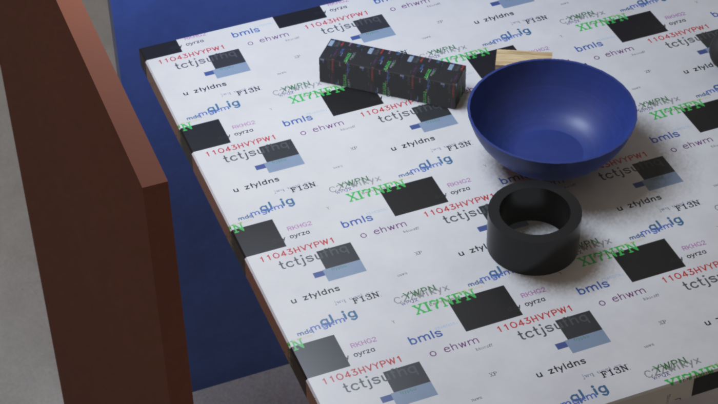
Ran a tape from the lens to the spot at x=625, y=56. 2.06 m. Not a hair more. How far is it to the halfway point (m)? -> Going by the figure you gave, it's 1.03 m.
